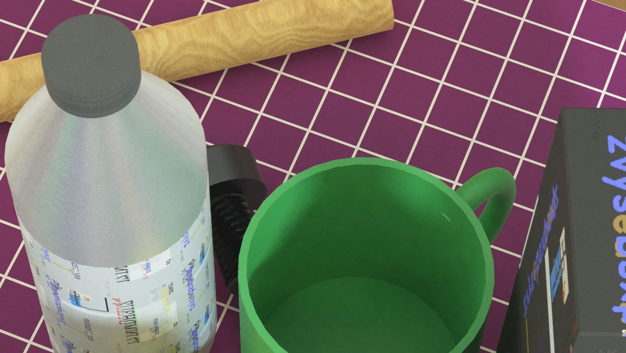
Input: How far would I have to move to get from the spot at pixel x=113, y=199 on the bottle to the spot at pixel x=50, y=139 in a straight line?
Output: Around 1.1 in
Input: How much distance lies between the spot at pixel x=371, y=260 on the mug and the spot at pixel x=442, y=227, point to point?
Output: Around 2.3 in
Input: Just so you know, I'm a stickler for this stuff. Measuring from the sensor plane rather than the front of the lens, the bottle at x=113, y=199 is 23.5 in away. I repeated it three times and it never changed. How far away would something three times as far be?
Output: 70.5 in
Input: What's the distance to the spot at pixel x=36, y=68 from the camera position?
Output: Around 30.3 in
